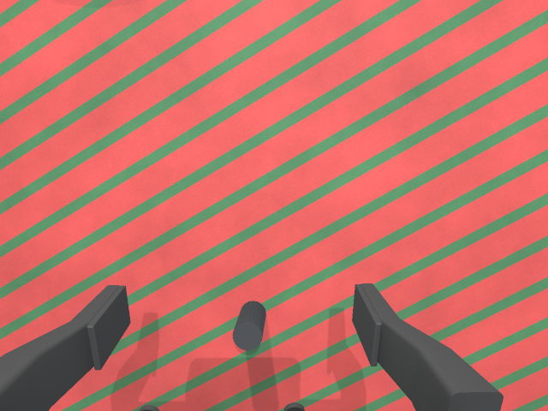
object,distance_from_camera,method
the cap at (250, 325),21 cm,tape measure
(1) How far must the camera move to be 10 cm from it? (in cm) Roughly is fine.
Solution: 11 cm.
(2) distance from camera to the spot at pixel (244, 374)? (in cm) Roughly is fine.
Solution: Roughly 25 cm.
